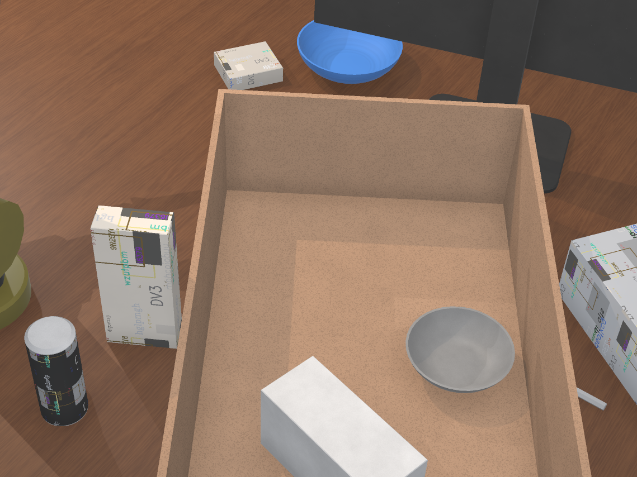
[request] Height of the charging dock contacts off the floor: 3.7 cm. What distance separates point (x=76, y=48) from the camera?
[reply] around 176.7 cm
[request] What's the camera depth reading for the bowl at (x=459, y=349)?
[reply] around 134.5 cm
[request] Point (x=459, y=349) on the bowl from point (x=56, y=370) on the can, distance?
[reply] around 47.8 cm
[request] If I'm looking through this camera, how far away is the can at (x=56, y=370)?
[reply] around 117.9 cm
